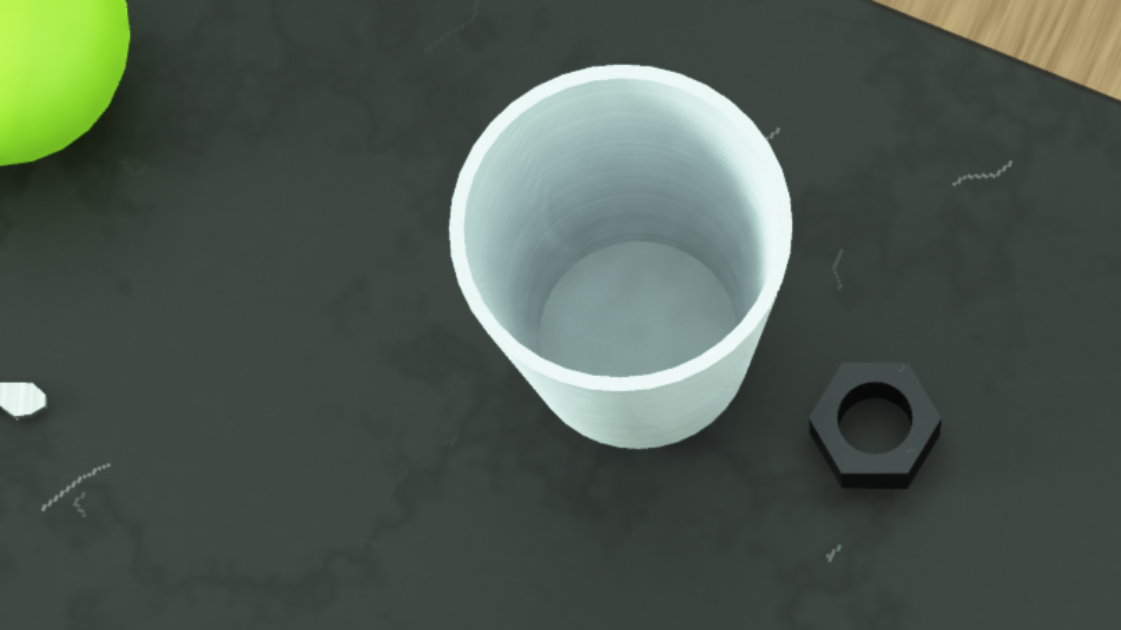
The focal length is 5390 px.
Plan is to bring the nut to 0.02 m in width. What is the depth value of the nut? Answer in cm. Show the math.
Physical size ≈ 2.9 cm
Opposite edges: (809, 426), (940, 426)
Apparent size = 940 − 809 = 131 px
Distance = focal length × physical size ÷ apparent size = 5390 × 2.9 ÷ 131 = 119.3 cm
